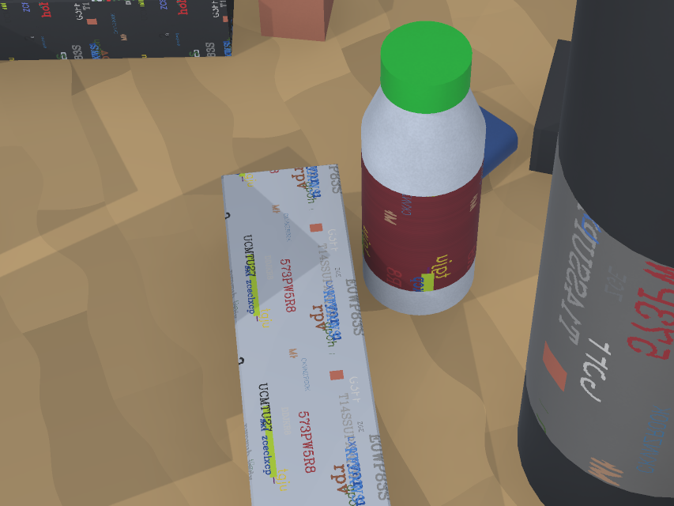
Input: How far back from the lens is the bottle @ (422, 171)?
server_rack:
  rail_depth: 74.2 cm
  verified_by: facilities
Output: Maybe 52 cm.
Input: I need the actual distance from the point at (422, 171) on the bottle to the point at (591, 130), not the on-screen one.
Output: It comes to 13.2 cm.
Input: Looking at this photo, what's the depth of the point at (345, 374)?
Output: Roughly 52.3 cm from the viewpoint.
